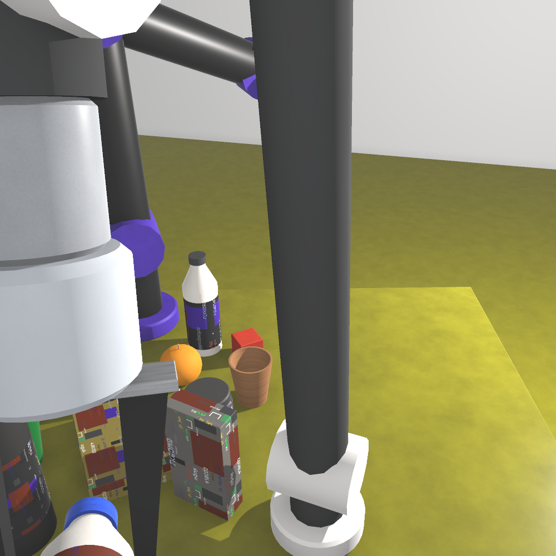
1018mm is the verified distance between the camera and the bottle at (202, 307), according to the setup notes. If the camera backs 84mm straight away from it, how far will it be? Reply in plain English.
That comes to 1102mm.
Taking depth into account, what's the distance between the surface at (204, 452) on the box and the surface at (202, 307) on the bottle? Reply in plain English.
It comes to 341mm.
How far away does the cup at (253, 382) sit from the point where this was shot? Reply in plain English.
The depth is 914mm.
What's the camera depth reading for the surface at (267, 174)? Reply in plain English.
That's 463mm.
